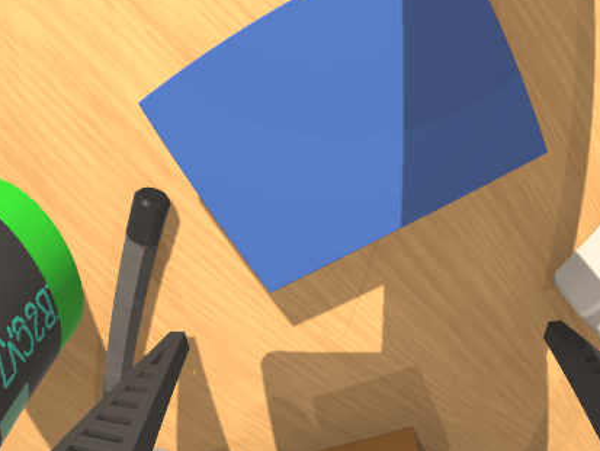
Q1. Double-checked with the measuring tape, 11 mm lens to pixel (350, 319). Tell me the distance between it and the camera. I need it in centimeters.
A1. That 11 mm doesn't fit this picture. I'd estimate 11 cm.

